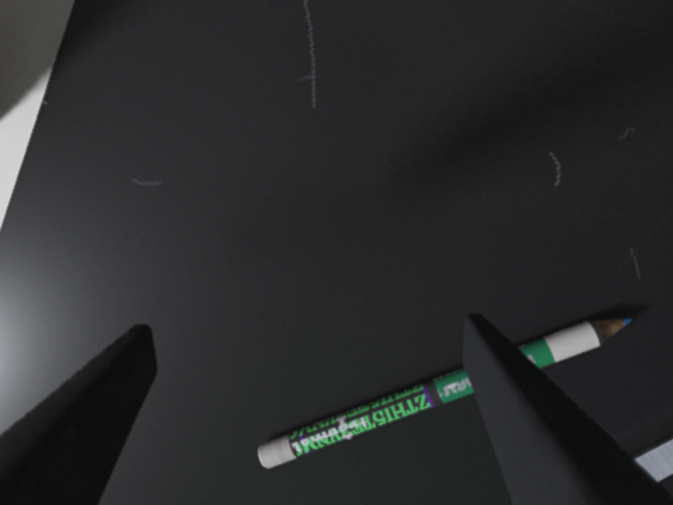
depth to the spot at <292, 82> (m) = 0.17
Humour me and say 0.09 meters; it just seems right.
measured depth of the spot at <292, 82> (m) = 0.17
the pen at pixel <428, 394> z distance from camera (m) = 0.19
